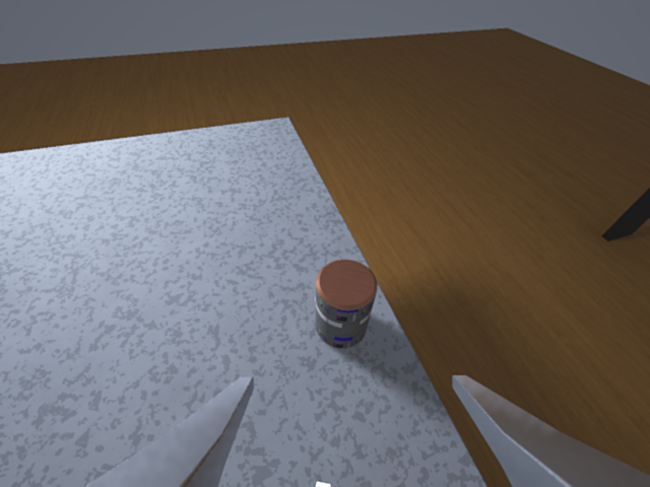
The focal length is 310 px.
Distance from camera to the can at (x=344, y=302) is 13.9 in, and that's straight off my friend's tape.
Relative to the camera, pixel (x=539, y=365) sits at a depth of 50.8 in.
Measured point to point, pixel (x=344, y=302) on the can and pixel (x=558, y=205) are 86.9 in apart.
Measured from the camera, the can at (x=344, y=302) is 13.9 in away.
